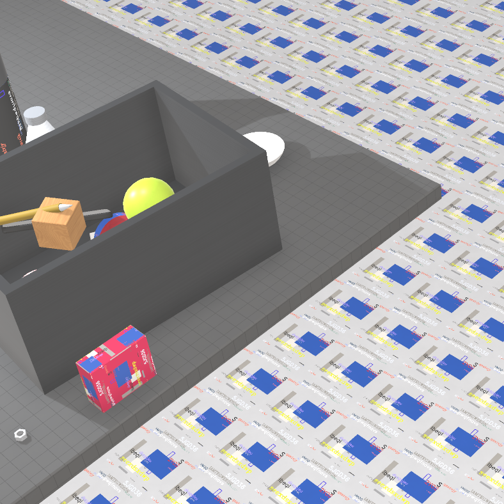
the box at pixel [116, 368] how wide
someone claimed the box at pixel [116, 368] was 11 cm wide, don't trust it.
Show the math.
Distance ~ 134.1 cm
Opposite edges: (85, 390), (148, 346)
Span in pixels = sqrt((148 - 85)**2 + (390 - 346)**2) = 77 px
Focal length ~ 1110 px
Actual span = distance * span in pixels / focal length = 134.1 * 77 / 1110 = 9.3 cm
